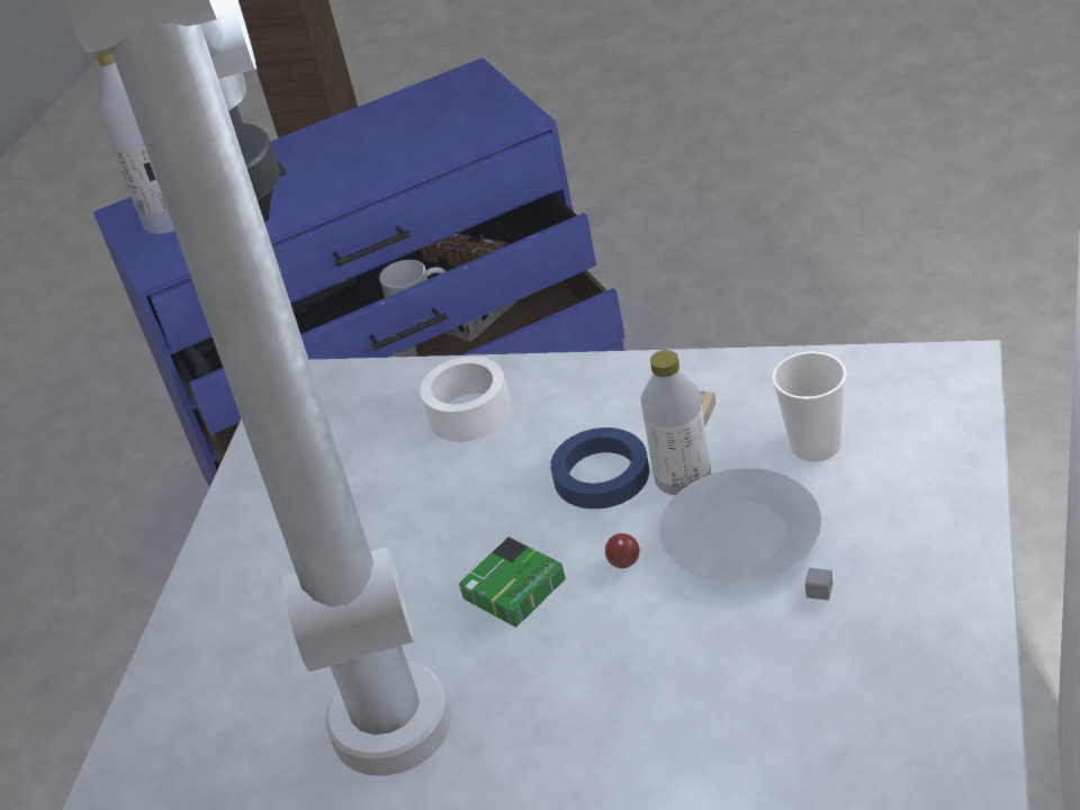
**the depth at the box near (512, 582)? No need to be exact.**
1.7 m

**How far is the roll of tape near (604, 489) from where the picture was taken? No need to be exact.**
1.8 m

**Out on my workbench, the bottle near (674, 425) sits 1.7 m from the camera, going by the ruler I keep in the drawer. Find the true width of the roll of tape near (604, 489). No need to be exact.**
0.1 m

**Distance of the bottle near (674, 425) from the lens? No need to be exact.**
1.7 m

